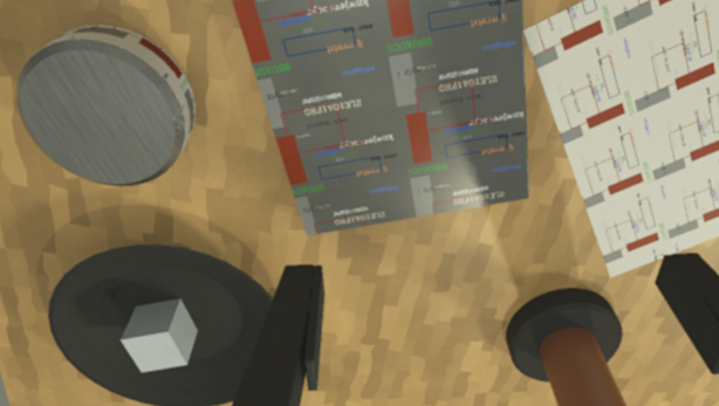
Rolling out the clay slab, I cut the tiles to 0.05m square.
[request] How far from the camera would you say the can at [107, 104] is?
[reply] approx. 0.312m
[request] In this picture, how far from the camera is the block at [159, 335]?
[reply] approx. 0.399m
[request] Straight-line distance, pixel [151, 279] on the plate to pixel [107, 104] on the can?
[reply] approx. 0.149m
